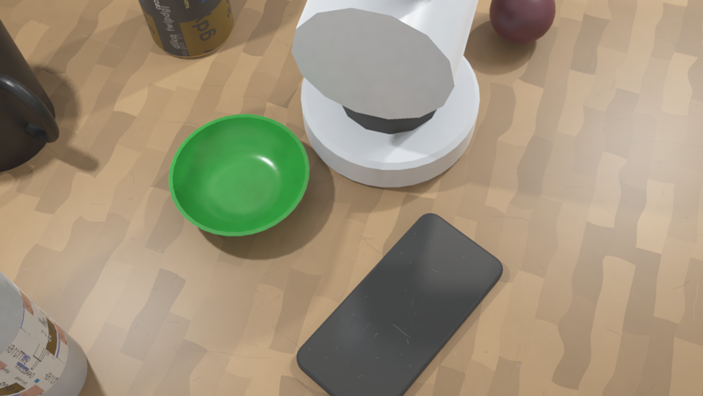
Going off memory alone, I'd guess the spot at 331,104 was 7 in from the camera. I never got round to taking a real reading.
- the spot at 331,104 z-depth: 24 in
